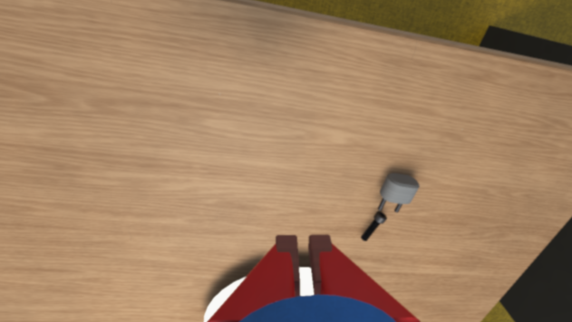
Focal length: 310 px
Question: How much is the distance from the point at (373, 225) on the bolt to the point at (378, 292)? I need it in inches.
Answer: 9.2 in

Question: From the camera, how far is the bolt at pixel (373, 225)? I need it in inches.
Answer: 13.1 in

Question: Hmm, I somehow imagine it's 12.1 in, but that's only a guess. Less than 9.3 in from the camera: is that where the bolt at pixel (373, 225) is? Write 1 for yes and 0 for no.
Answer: 0

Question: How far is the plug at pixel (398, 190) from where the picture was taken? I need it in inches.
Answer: 11.6 in

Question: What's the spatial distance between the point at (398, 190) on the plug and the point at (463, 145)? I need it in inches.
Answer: 3.1 in

